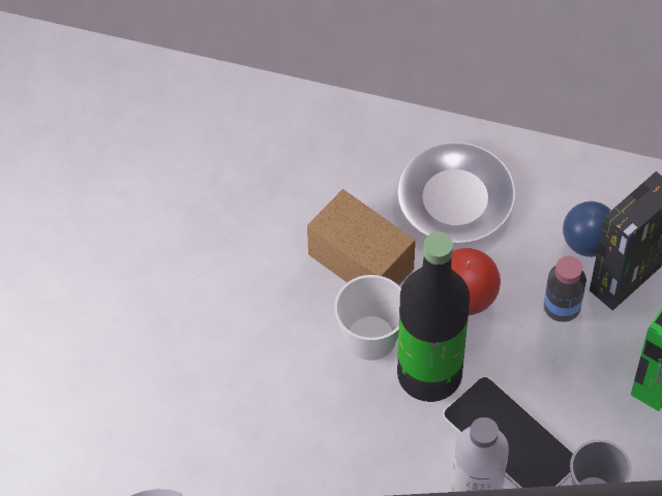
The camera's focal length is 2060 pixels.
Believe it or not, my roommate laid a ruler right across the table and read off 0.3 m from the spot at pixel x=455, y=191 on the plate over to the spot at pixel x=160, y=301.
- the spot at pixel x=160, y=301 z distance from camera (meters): 1.91
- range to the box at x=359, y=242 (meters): 1.87
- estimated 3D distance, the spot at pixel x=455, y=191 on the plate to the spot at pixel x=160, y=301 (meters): 0.3
